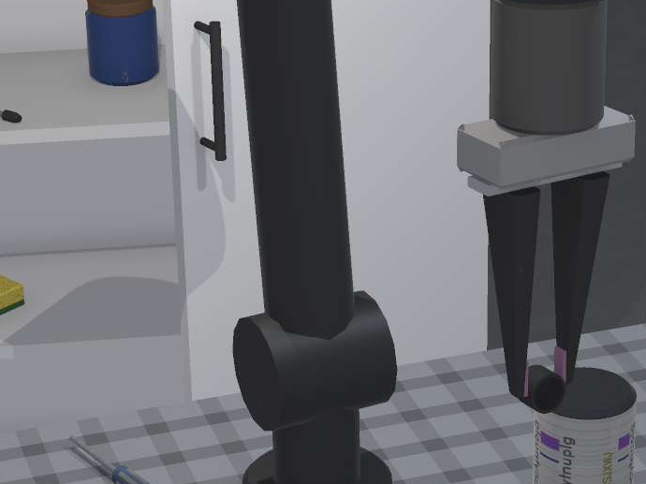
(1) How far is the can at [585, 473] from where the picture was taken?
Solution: 57 inches.
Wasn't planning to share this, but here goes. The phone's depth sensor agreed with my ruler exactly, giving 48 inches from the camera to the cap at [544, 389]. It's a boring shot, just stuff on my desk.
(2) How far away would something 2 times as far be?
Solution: 96 inches.
